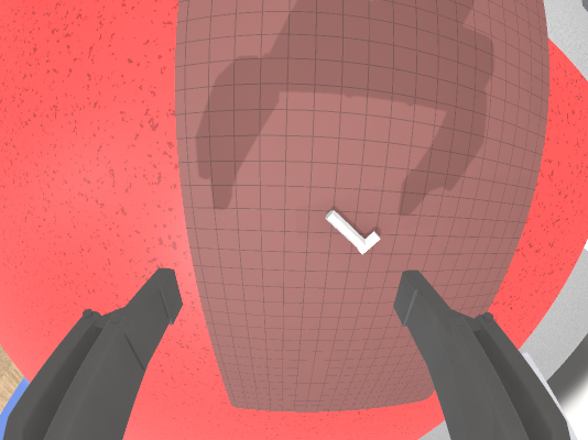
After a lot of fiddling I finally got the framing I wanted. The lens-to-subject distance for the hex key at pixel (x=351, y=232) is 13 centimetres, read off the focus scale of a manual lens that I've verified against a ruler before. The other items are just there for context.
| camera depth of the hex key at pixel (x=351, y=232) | 13 centimetres. |
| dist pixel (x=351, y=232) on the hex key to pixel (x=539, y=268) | 18.9 centimetres. |
